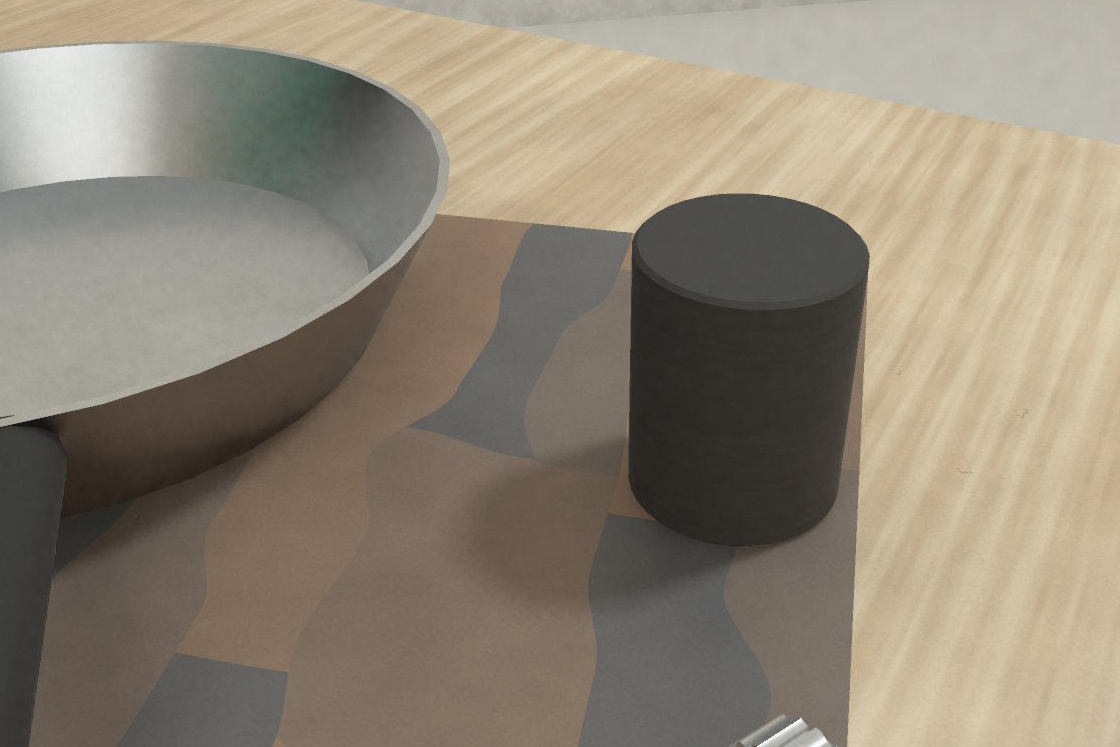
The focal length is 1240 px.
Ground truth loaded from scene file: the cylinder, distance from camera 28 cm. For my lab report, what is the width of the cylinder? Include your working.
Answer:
Depth = 28.0 cm (your figure)
Opposite edges: (630, 366), (853, 373)
Size in the image = sqrt((853 - 630)^2 + (373 - 366)^2) = 223 px
Actual size = depth * size in the image / focal length = 28.0 * 223 / 1240 = 5.0 cm
